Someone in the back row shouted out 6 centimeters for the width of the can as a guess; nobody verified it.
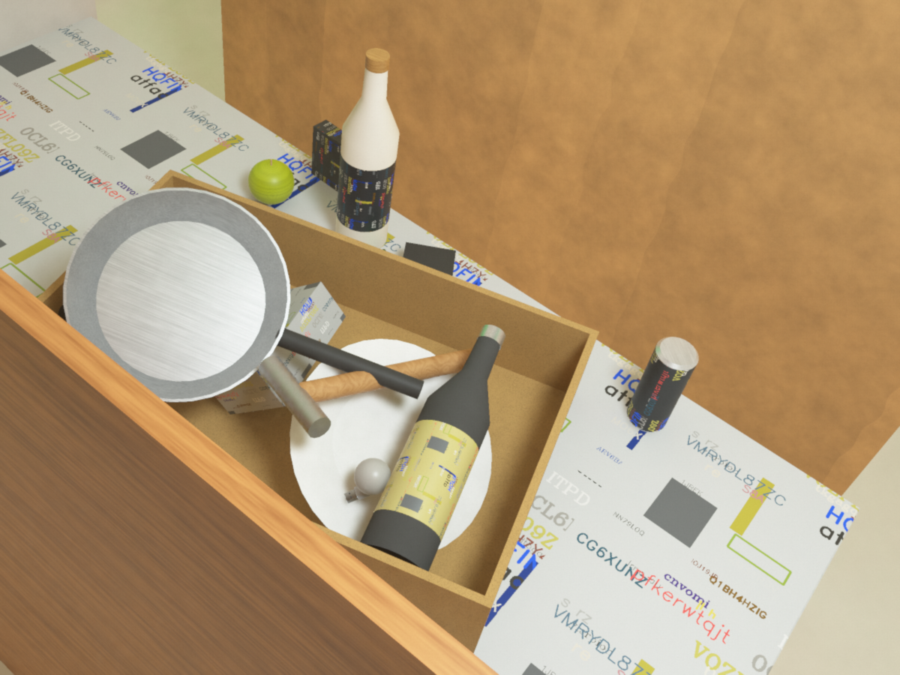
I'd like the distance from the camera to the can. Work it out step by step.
Actual size ≈ 5.1 cm
Opposite edges: (642, 375), (681, 394)
Size in pixels = √((681 - 642)² + (394 - 375)²) = 43 px
Focal length ≈ 940 px
Depth = focal length × actual size / size in pixels = 940 × 5.1 / 43 = 111.5 cm
